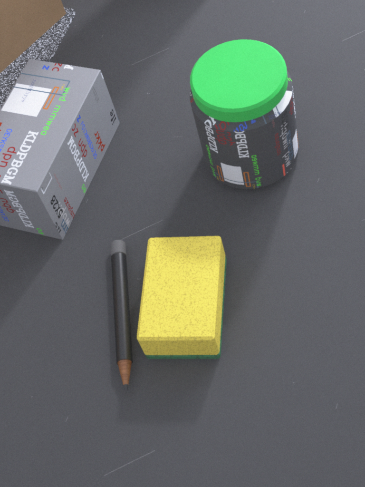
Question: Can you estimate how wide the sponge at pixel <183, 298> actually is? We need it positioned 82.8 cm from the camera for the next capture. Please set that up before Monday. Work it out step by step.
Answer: Distance ≈ 64.6 cm
Edges: (141, 294), (223, 299)
Size in pixels = √((223 - 141)² + (299 - 294)²) = 82 px
Focal length ≈ 870 px
Real size = distance · size in pixels / focal length = 64.6 · 82 / 870 = 6.1 cm
